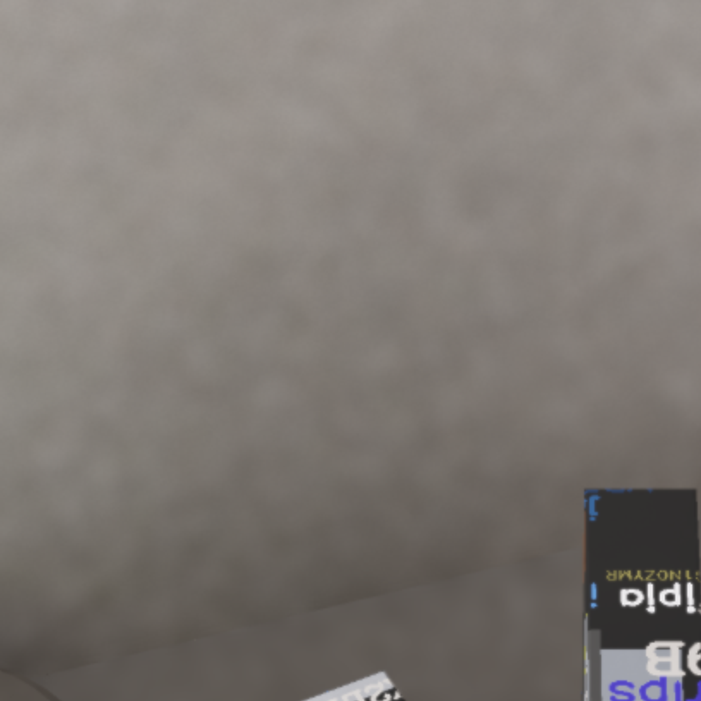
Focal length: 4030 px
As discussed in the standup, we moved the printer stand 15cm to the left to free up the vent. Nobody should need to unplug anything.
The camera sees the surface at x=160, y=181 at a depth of 91.3cm.
